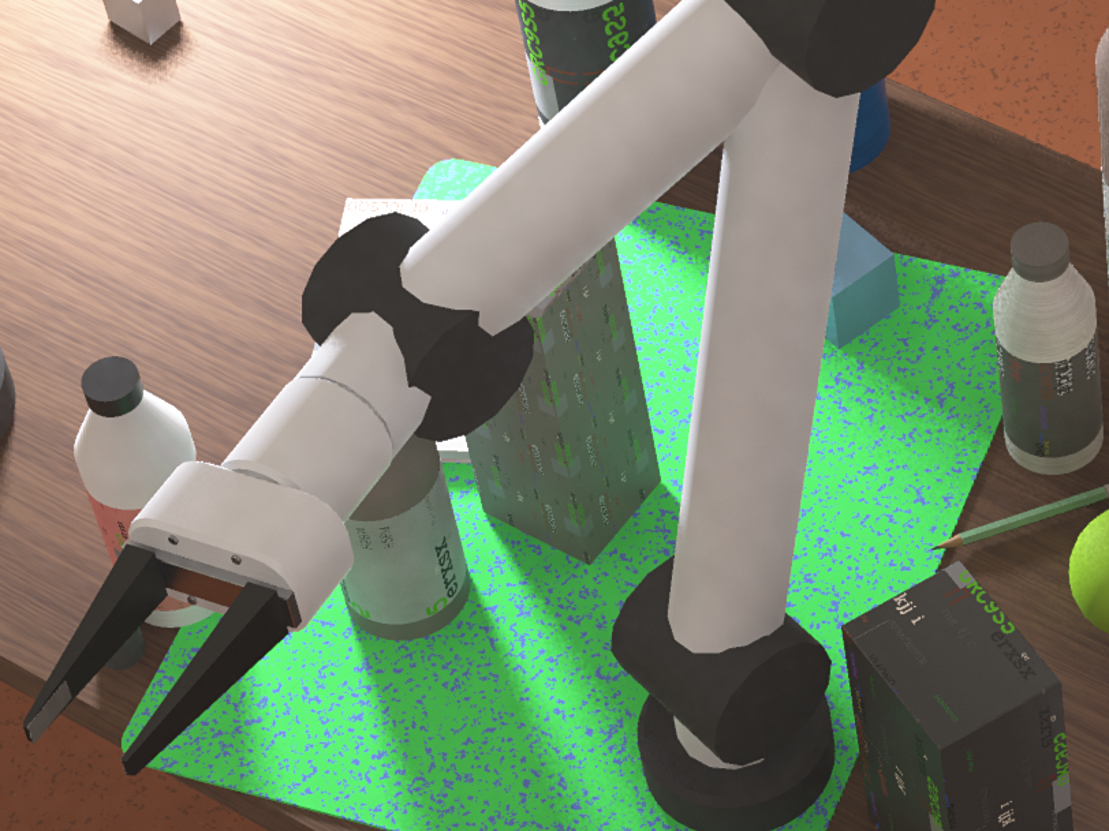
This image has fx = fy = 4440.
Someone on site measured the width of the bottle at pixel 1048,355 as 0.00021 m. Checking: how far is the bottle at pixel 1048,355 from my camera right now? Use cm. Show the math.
0.00021 m can't be right, so I'll go by the picture.
Actual size ≈ 5.2 cm
Endpoints: (998, 352), (1097, 344)
Size in the image = √((1097 - 998)² + (352 - 344)²) = 99 px
Distance = focal length × actual size / size in the image = 4440 × 5.2 / 99 = 233.2 cm
